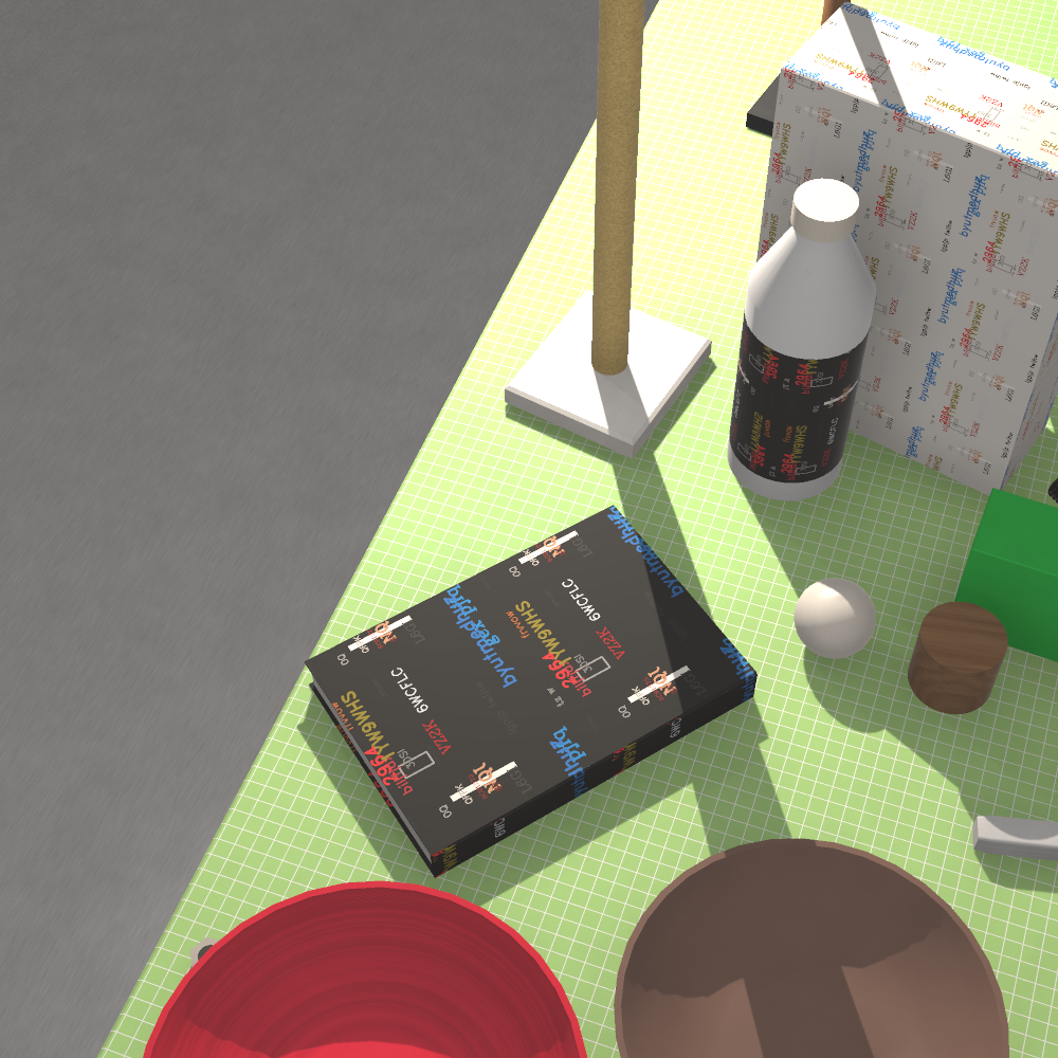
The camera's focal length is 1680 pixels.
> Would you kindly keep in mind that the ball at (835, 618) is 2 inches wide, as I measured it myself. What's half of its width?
1 inch.
